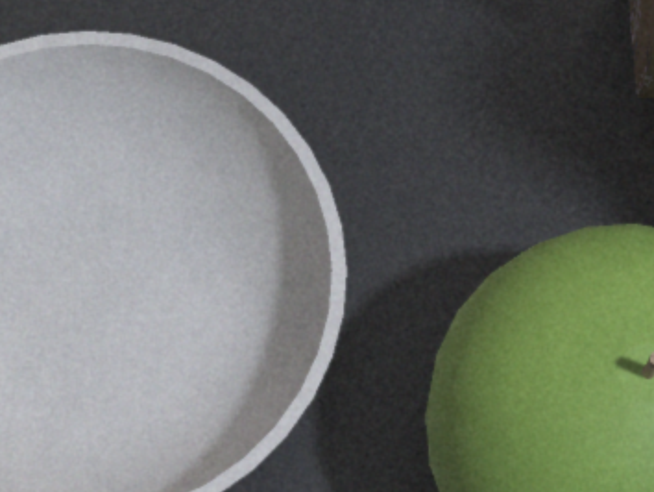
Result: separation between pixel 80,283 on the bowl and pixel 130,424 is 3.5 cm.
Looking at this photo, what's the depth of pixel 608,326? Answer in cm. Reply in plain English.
39.3 cm.
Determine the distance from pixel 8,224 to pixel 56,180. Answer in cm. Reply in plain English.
It comes to 1.5 cm.
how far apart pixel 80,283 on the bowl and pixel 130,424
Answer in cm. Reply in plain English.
I get 3.5 cm.
